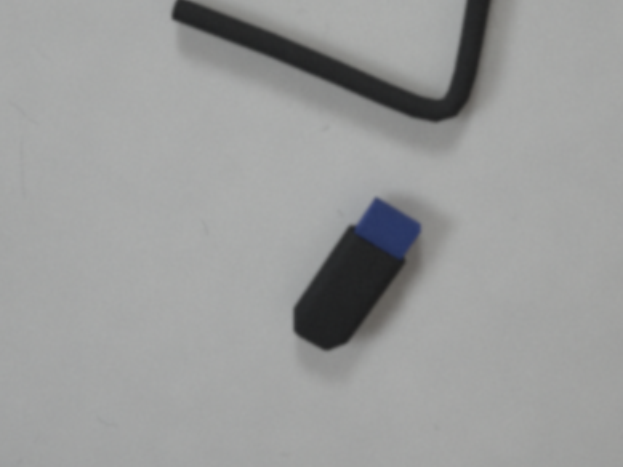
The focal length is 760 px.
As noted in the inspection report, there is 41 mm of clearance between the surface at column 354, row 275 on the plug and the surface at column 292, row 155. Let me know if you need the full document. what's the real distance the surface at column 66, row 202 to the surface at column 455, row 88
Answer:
125 mm
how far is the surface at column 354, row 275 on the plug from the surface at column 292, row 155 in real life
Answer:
41 mm
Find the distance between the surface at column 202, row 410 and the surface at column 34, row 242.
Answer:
79 mm
